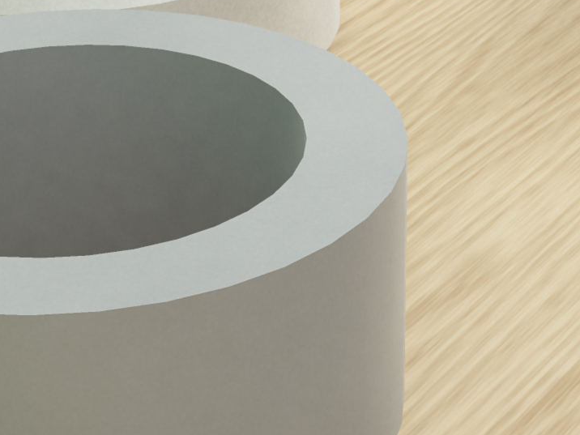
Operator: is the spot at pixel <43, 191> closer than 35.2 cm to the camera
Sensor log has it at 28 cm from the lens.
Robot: Yes.
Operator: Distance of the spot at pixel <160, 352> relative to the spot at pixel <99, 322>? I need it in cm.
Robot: 0.8
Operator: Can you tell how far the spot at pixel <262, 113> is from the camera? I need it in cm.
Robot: 26.3
